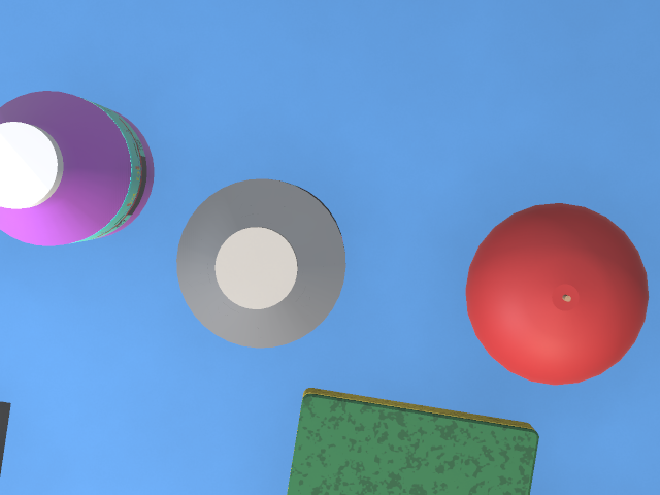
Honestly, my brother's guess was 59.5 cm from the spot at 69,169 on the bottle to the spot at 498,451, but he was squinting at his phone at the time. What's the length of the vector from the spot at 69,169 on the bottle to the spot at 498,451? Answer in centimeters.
26.1
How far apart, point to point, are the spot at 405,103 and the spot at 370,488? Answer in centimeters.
17.2
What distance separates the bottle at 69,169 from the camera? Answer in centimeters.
80.5
